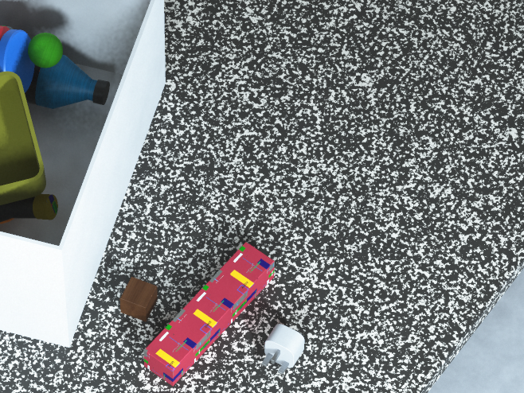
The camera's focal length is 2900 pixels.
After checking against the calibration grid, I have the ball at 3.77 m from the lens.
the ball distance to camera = 3.77 m
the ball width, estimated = 0.04 m
